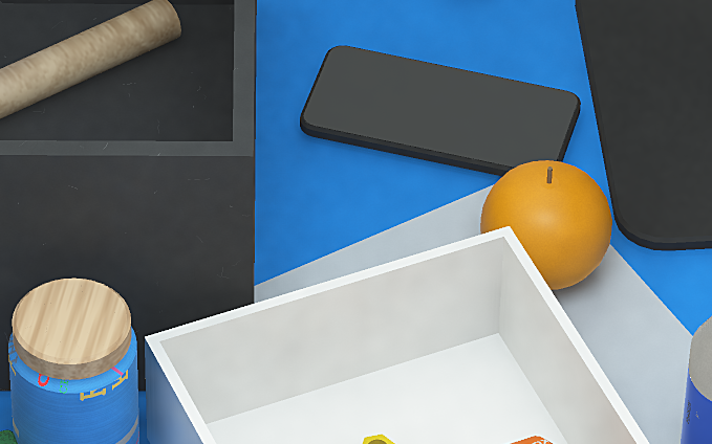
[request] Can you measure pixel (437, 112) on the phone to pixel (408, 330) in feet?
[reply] About 0.6 feet.
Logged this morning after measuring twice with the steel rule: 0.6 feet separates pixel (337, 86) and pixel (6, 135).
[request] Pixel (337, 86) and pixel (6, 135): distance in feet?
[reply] 0.6 feet.
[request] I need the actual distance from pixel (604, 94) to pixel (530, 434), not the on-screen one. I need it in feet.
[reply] About 0.8 feet.
